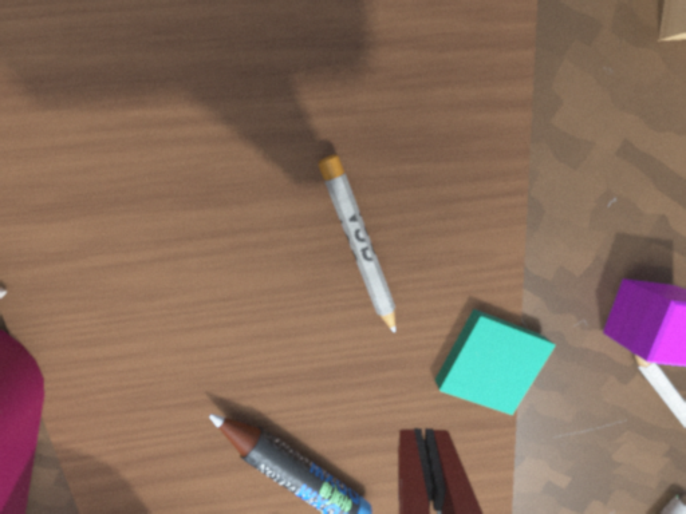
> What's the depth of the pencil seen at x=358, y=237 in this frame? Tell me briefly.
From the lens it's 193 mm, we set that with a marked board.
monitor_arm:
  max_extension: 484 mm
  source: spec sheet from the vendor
No need to estimate: it's 193 mm.
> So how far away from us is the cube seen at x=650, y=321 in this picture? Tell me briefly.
That's 204 mm.
